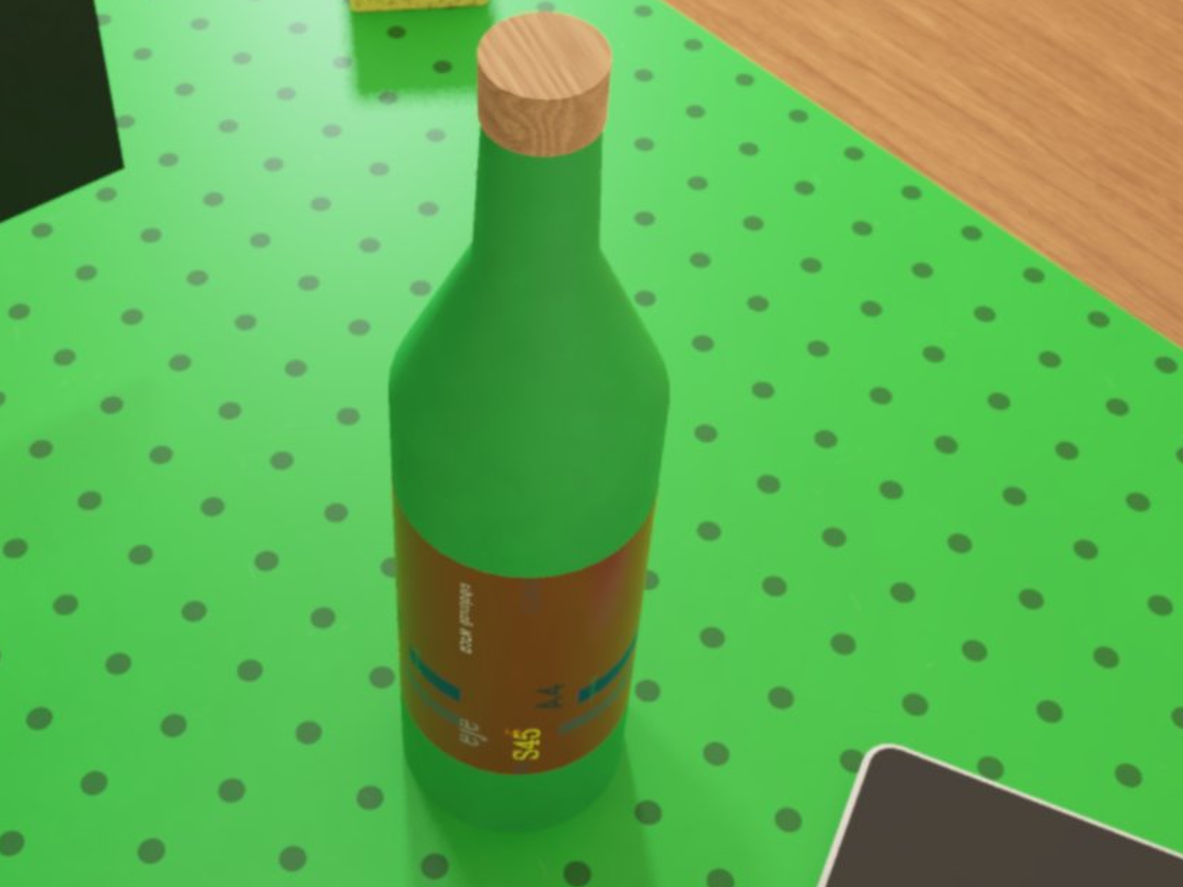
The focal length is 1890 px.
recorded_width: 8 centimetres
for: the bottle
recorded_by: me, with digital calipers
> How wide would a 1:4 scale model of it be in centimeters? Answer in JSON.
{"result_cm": 2}
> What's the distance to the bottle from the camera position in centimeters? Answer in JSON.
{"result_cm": 52.8}
